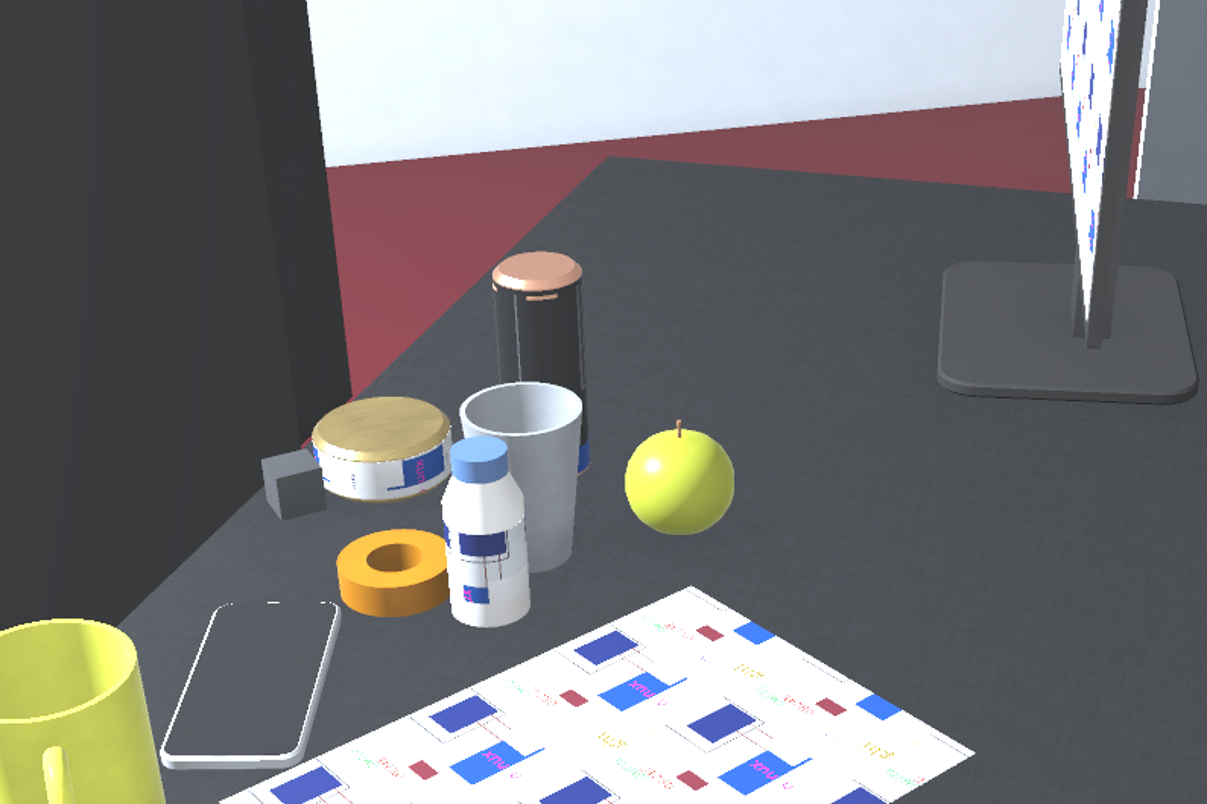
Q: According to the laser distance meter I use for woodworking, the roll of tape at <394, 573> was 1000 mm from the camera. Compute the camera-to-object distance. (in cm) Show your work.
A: Distance ≈ 100.0 cm (as stated)
There's nothing to calculate: the depth is 100.0 cm.
